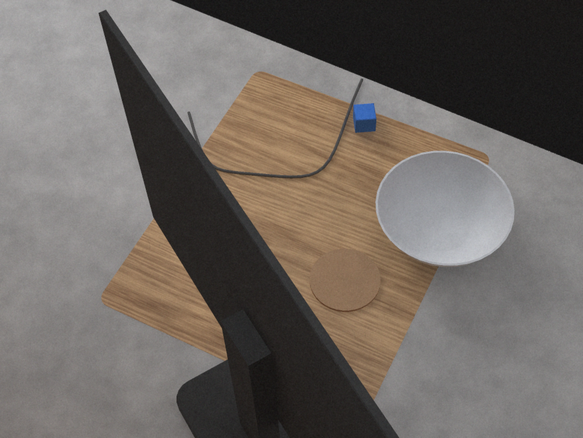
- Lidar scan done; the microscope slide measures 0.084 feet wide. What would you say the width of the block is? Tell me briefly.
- The width of the block is 0.1 feet.
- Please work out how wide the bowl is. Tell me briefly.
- The physical width of the bowl comes out to 0.6 feet.
